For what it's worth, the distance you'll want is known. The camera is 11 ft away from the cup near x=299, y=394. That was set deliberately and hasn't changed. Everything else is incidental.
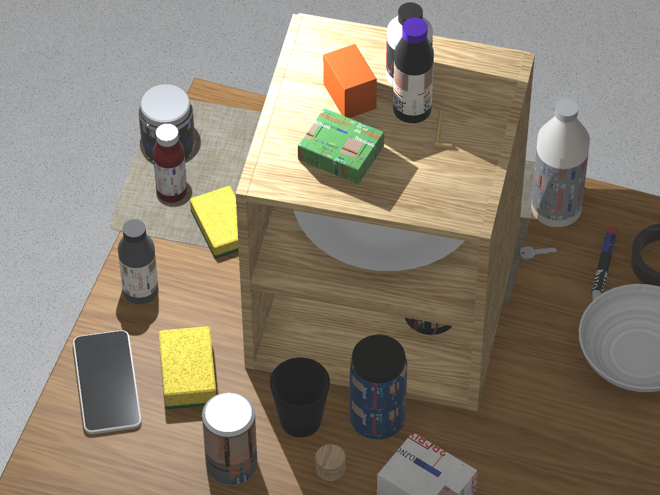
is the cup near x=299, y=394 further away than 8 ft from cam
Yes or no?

yes

